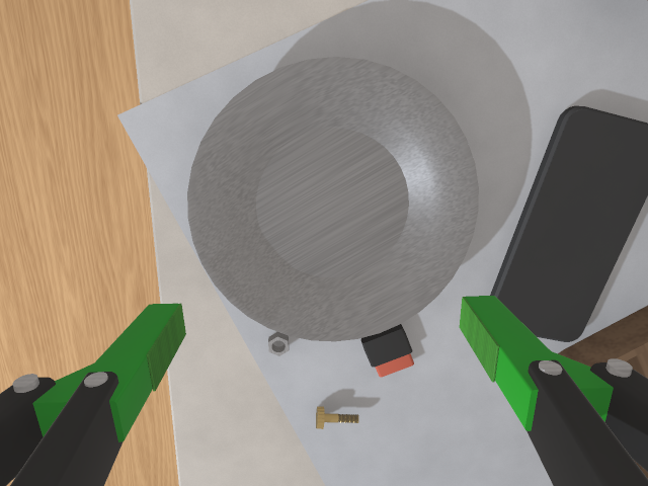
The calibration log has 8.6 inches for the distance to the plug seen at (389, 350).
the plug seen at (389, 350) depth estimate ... 8.6 inches
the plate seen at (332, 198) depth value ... 7.6 inches
